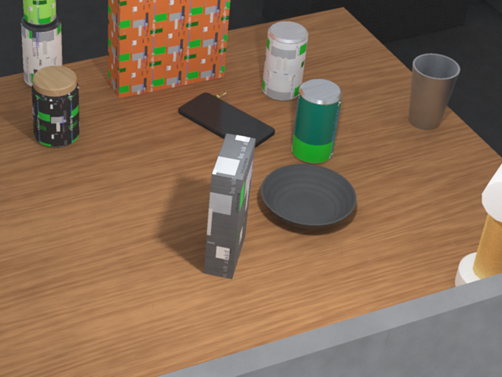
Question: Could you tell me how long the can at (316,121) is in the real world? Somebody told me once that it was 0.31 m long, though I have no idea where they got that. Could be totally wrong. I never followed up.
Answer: 0.13 m

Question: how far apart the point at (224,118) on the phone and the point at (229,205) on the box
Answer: 0.38 m

